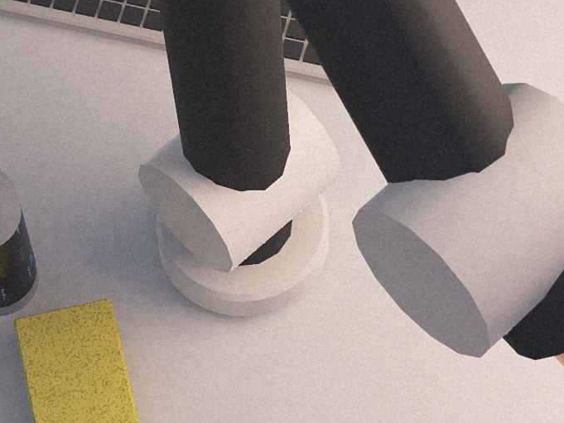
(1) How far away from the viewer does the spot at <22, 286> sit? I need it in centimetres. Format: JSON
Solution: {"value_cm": 152.8}
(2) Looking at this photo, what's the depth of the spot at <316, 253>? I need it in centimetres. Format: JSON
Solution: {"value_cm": 153.7}
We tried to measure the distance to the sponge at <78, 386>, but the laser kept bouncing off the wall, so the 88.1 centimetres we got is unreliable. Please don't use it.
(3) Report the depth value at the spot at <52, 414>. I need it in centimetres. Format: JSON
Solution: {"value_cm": 147.9}
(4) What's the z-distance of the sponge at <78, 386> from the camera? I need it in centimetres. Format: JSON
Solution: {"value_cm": 148.9}
